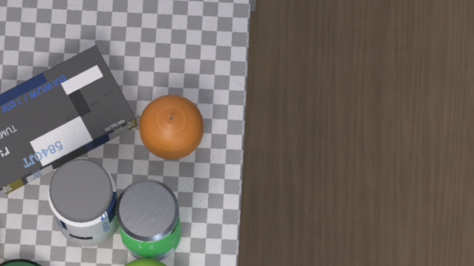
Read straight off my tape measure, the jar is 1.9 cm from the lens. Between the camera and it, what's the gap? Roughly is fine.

About 1.9 m, going by the photo. Is 1.9 cm a typo?

